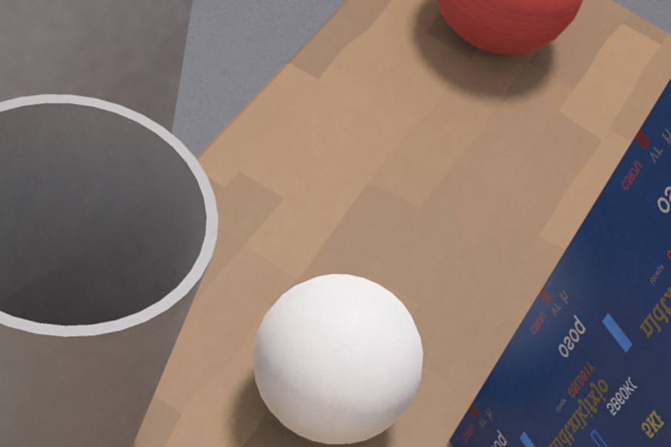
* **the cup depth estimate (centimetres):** 39.7
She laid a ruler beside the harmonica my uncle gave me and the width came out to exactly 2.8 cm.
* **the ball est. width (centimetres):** 5.5
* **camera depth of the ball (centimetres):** 40
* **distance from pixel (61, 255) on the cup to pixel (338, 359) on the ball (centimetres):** 9.2
